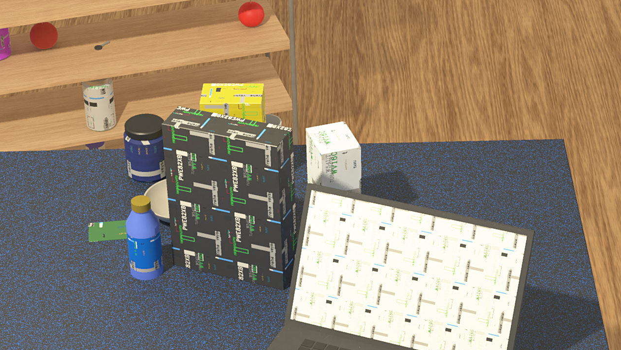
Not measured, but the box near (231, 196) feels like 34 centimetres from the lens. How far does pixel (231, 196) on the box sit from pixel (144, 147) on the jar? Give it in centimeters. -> Around 33 centimetres
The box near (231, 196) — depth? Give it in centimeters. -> Around 281 centimetres
